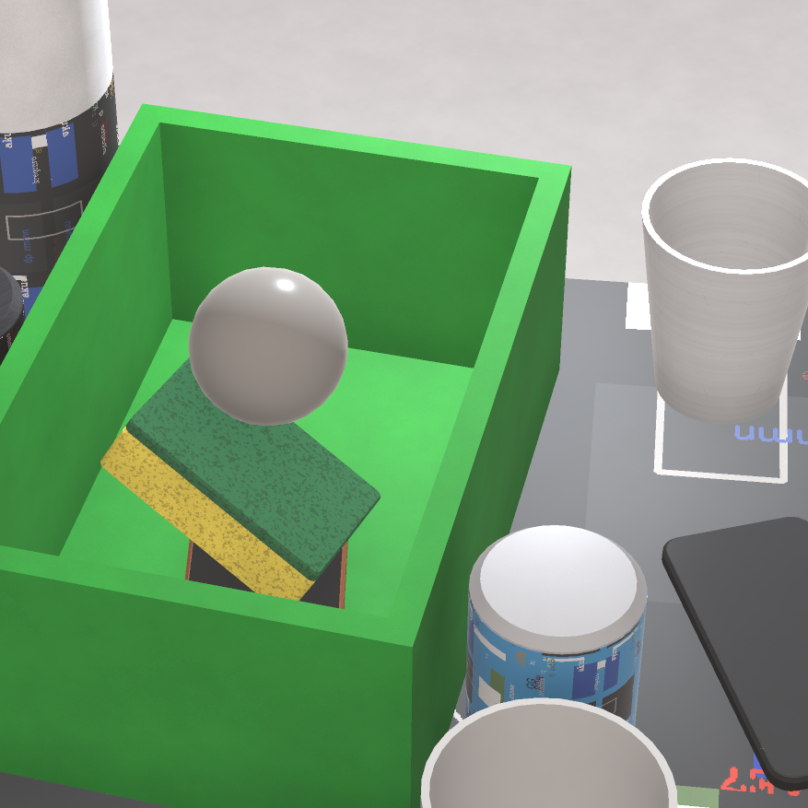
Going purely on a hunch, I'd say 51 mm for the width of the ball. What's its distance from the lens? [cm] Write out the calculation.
Physical size ≈ 6.5 cm
Edge pixels: (197, 381), (338, 311)
Apparent size = √((338 - 197)² + (381 - 311)²) = 157 px
Focal length ≈ 2700 px
Distance = focal length · physical size / apparent size = 2700 · 6.5 / 157 = 111.8 cm
